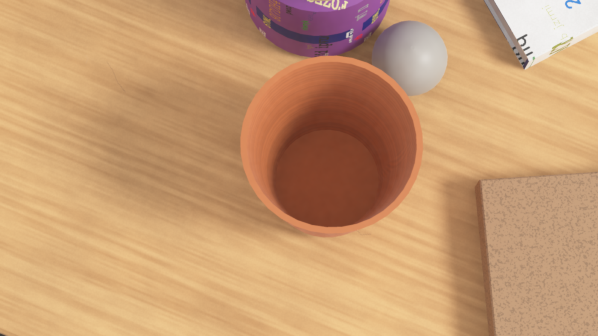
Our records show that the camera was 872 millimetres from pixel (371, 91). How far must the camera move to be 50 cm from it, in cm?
37.2 cm
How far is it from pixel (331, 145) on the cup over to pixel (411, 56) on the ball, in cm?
7.9 cm
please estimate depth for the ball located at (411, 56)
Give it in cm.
91.3 cm
